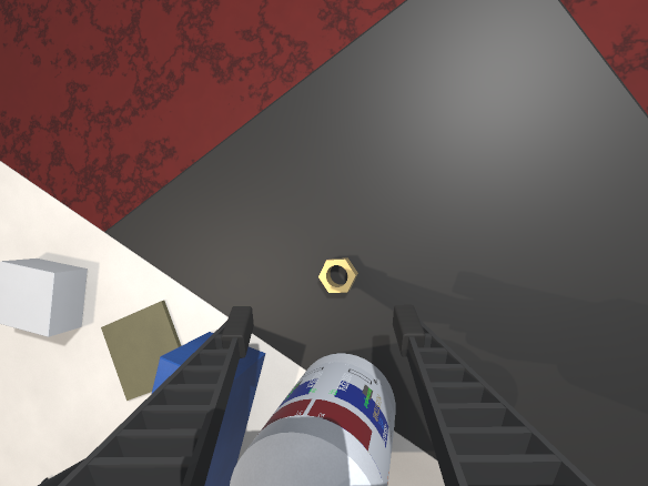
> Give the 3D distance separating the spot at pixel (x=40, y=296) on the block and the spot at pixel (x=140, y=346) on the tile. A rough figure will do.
7cm
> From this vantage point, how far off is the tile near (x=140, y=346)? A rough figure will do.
26cm
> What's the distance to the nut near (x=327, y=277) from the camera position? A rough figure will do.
22cm
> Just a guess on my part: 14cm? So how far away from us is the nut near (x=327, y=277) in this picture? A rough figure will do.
22cm
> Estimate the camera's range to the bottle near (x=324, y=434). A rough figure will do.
14cm
